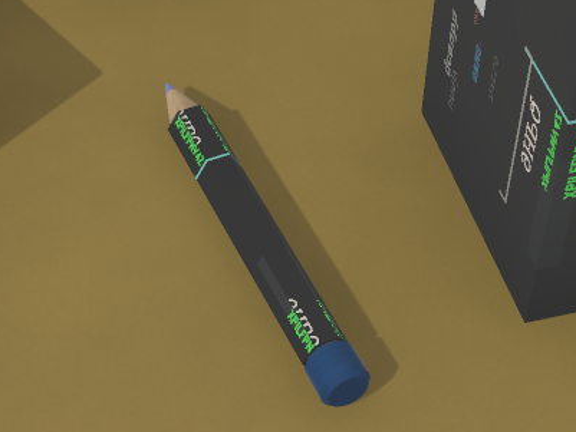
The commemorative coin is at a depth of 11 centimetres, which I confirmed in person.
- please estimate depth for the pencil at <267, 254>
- Maybe 29.7 centimetres.
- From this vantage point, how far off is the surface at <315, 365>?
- I'd estimate 28.1 centimetres.
